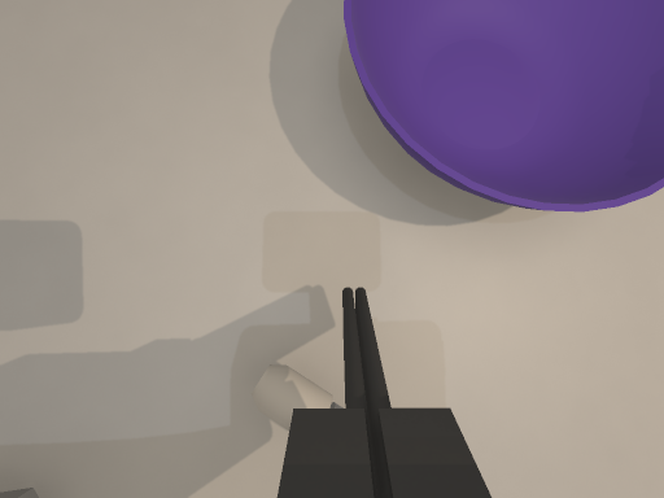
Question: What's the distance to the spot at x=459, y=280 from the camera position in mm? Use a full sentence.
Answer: In camera coordinates, the spot at x=459, y=280 has a depth of 161 mm.

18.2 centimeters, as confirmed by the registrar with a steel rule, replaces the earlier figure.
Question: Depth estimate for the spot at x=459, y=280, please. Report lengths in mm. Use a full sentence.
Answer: The distance from the camera to the spot at x=459, y=280 is 182 mm.

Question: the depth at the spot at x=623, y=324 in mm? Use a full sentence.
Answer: Relative to the camera, the spot at x=623, y=324 sits at a depth of 184 mm.

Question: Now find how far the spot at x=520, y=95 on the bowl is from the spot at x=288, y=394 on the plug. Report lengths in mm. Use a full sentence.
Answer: The straight-line distance between the spot at x=288, y=394 on the plug and the spot at x=520, y=95 on the bowl is 230 mm.

